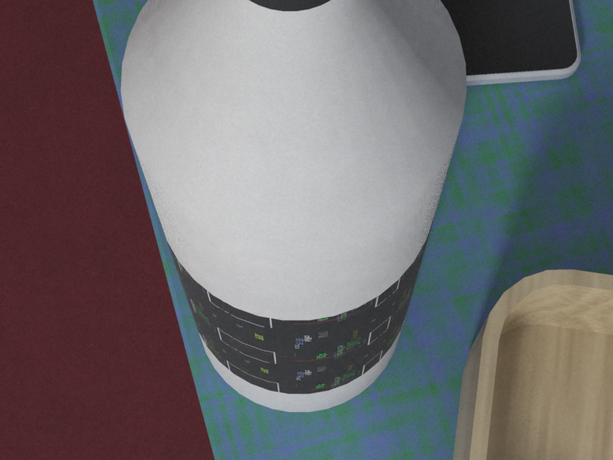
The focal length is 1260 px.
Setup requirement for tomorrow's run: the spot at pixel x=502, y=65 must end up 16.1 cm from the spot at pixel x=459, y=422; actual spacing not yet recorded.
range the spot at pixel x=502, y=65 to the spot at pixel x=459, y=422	16.3 cm
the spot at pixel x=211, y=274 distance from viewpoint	35.8 cm
